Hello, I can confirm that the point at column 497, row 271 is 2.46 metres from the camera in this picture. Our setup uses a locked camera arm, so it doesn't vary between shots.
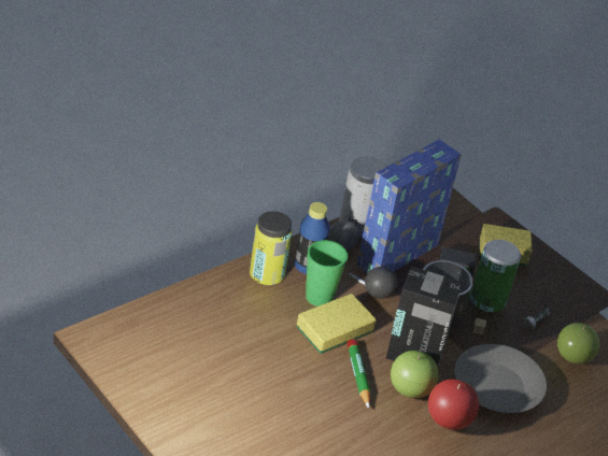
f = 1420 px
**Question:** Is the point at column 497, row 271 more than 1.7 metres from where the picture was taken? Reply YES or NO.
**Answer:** YES

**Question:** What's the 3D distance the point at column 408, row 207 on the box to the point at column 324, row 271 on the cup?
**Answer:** about 0.19 metres

